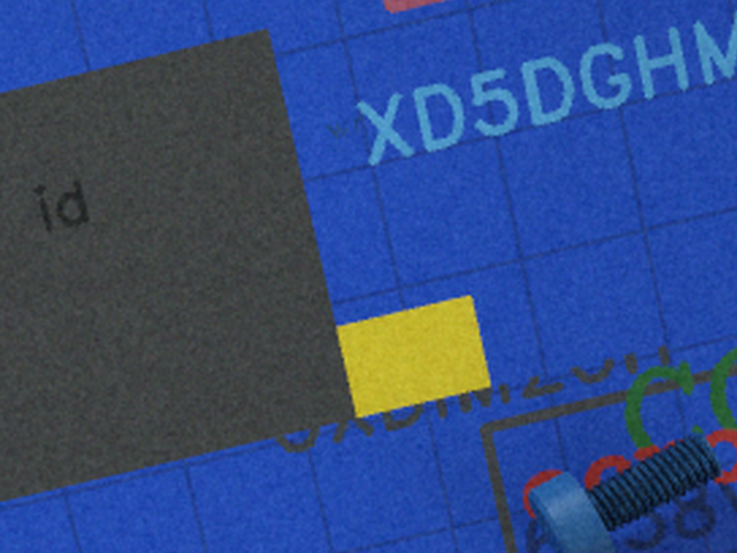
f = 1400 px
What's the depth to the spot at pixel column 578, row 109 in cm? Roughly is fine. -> 22 centimetres
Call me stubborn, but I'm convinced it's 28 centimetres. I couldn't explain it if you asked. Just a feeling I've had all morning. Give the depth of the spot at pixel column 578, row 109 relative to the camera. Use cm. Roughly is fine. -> 22 centimetres
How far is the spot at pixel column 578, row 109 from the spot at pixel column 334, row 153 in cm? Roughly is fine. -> 4 centimetres
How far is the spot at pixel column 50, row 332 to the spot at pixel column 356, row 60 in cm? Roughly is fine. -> 6 centimetres
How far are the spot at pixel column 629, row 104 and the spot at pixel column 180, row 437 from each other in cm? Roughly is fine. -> 9 centimetres
